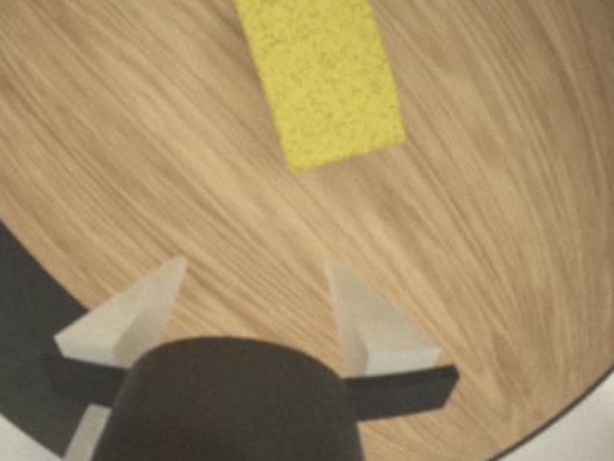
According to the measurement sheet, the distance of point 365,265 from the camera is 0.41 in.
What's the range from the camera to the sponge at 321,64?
6 in
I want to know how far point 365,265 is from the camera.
0.41 in can't be right. It looks like about 9.5 in.
